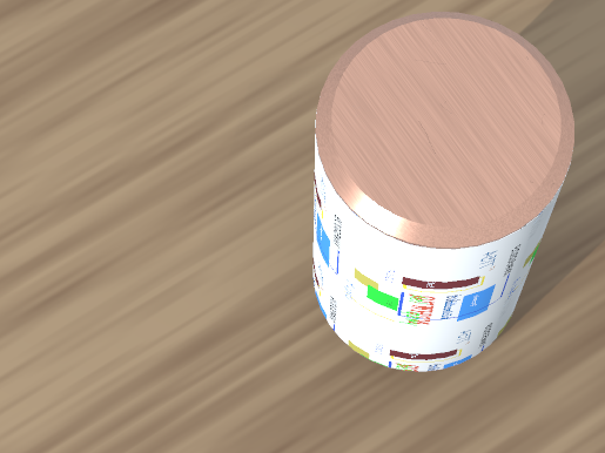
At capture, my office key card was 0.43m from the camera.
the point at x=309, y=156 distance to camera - 0.551m
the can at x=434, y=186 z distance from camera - 0.416m
